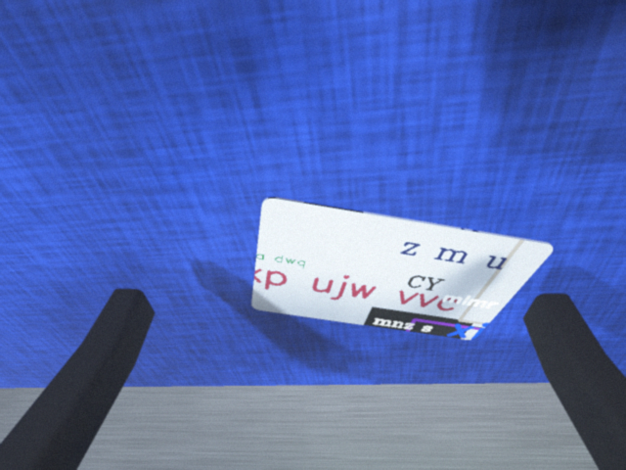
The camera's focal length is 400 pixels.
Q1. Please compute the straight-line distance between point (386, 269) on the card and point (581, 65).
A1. approximately 7.2 cm

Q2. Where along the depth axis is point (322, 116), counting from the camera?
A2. approximately 9.1 cm

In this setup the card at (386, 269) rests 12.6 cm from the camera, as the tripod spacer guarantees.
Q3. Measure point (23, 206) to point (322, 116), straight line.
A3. approximately 9.2 cm

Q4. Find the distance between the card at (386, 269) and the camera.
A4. 12.6 cm

